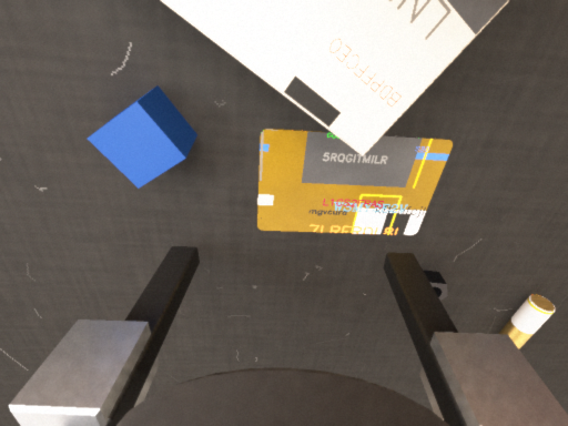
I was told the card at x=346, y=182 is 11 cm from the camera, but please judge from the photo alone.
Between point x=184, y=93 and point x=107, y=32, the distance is 3.1 cm.
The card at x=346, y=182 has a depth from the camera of 14.6 cm.
